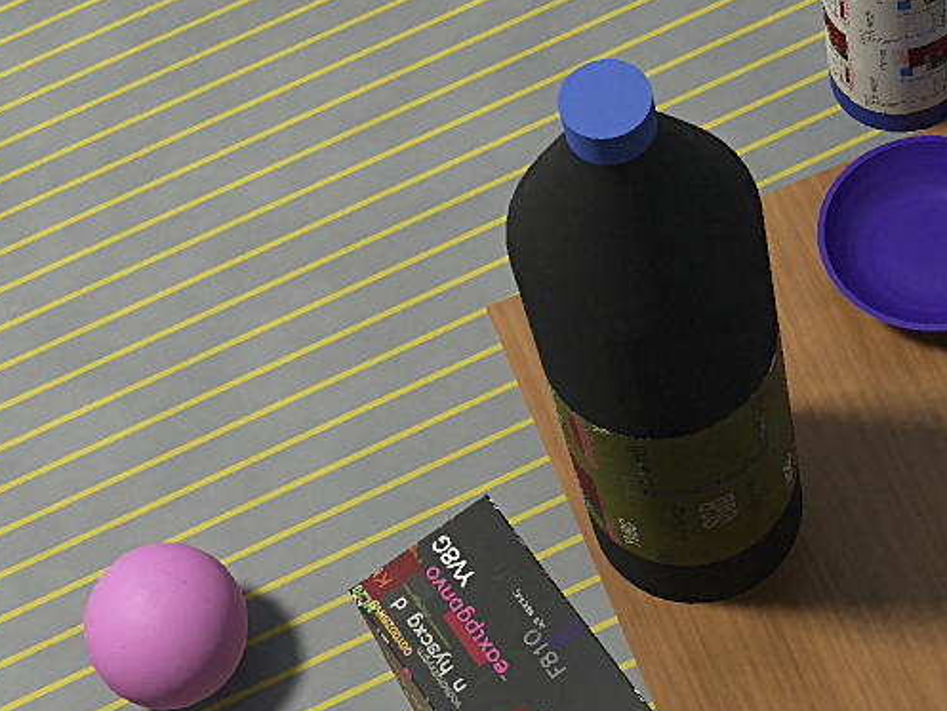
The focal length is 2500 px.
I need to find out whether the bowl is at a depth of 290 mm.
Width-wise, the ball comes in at 65 mm.
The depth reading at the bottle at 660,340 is 828 mm.
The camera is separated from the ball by 987 mm.
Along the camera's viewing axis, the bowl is 1083 mm out.
